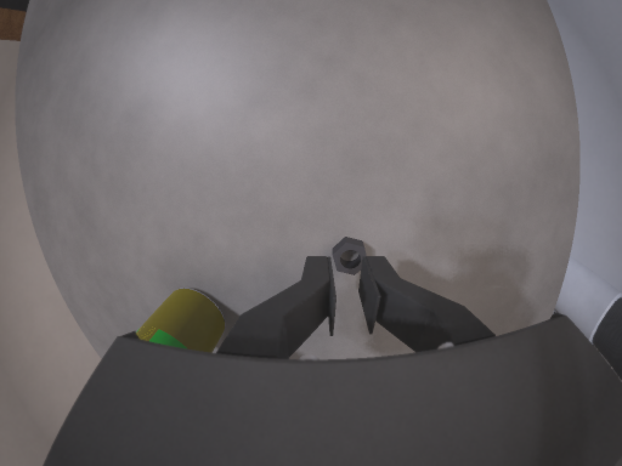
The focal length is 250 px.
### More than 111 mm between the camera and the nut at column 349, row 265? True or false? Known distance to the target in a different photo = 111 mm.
true

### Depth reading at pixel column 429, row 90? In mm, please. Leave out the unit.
113

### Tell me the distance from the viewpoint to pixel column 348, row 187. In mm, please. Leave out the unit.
137

